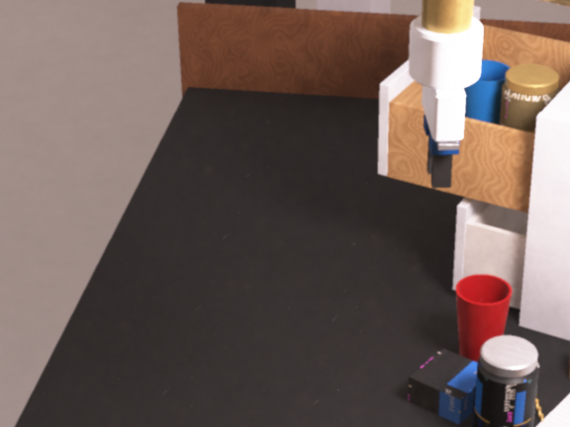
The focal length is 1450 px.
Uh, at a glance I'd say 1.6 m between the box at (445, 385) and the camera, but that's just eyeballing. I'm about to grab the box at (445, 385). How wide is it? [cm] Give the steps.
Distance ≈ 168.4 cm
Edge pixels: (416, 370), (474, 396)
Apparent size = √((474 − 416)² + (396 − 370)²) = 64 px
True size = distance × apparent size / focal length = 168.4 × 64 / 1450 = 7.4 cm
